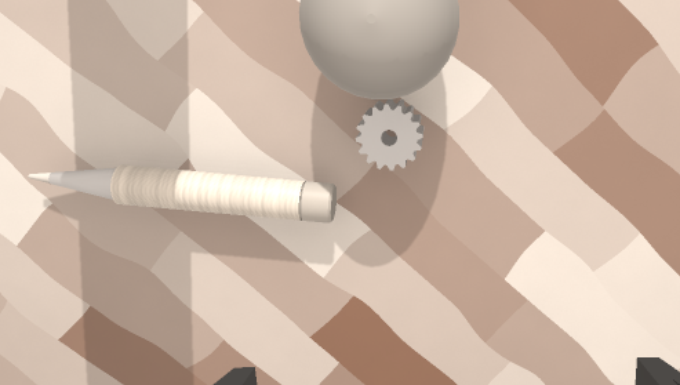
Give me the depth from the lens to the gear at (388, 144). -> 9.2 in
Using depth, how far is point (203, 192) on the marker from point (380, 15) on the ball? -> 4.4 in
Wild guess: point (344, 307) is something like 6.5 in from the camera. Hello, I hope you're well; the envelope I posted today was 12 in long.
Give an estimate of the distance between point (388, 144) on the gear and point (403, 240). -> 2 in
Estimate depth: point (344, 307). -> 10.8 in
